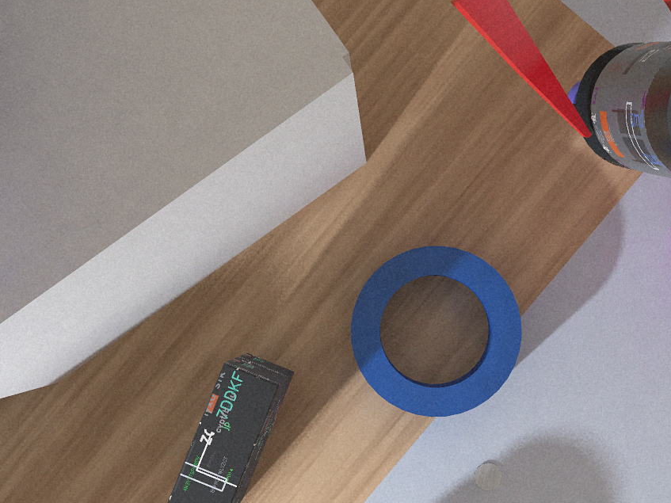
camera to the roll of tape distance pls ~1212 millimetres
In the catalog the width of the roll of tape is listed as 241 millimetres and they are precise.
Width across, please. 241 millimetres
